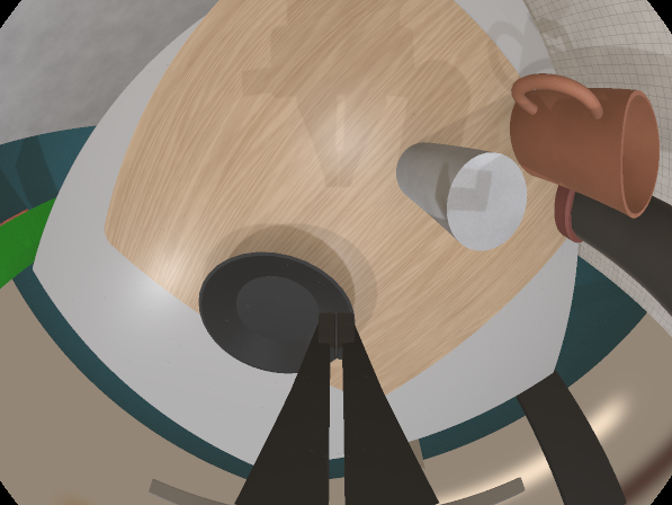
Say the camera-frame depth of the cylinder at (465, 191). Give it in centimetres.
about 9.5 cm
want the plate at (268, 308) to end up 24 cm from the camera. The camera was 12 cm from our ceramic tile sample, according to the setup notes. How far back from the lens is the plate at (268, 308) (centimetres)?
about 22.4 cm
